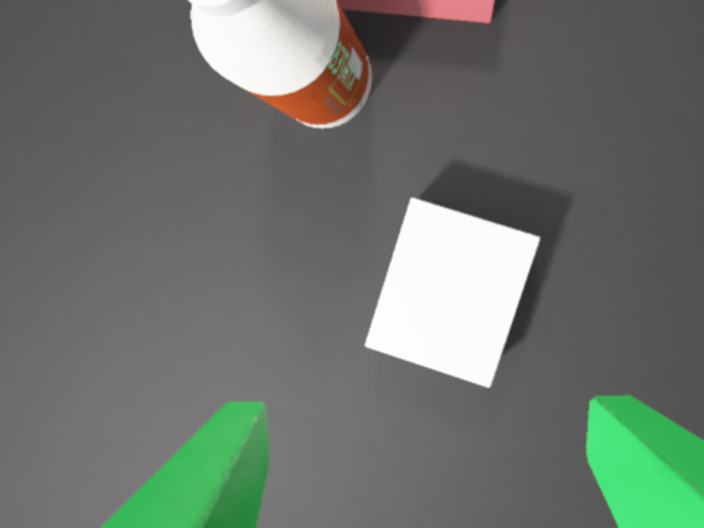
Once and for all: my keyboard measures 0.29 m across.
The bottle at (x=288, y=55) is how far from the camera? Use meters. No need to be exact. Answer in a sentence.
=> The distance from the camera to the bottle at (x=288, y=55) is 0.28 m.
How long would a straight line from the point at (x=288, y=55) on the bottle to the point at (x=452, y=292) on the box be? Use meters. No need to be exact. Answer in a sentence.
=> The segment joining the point at (x=288, y=55) on the bottle and the point at (x=452, y=292) on the box has a length of 0.17 m.
